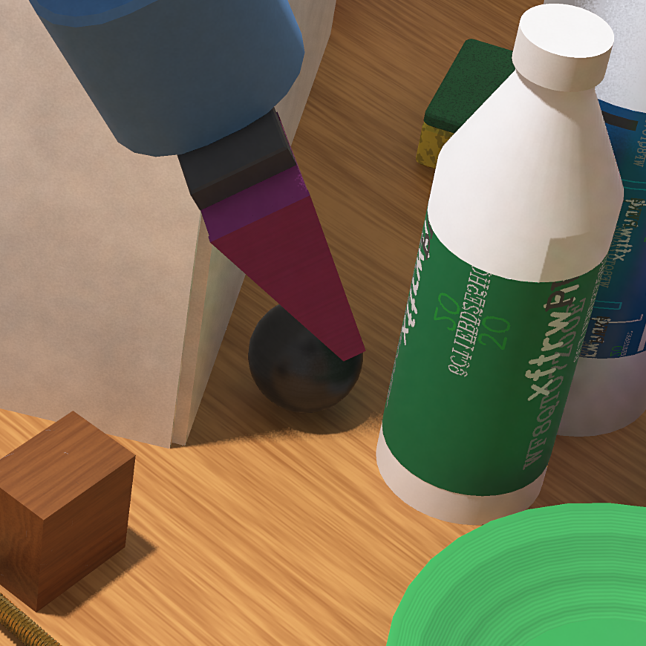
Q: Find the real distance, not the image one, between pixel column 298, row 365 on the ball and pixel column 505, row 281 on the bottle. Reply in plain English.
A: roughly 108 mm
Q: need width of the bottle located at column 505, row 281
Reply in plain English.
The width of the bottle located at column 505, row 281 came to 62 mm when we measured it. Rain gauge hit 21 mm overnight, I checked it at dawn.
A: 62 mm wide.
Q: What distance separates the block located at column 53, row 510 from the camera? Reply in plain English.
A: That's 729 mm.
